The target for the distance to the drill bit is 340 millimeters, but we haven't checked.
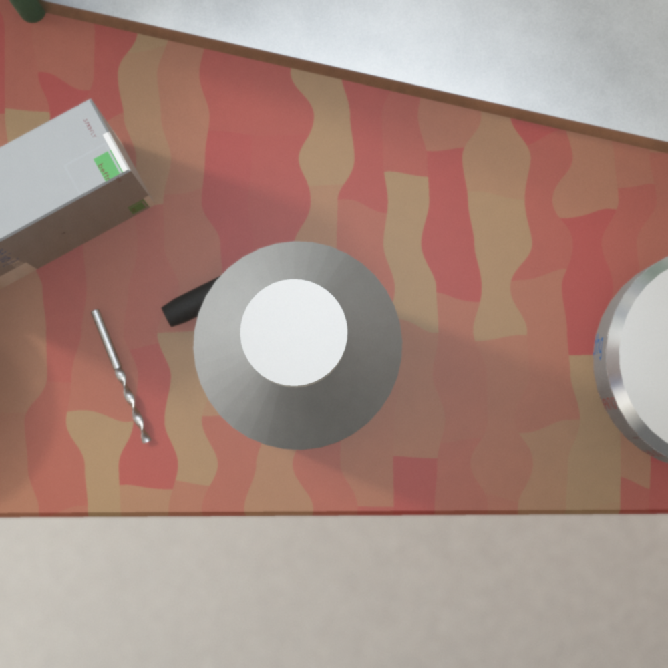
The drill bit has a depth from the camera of 554 millimeters.
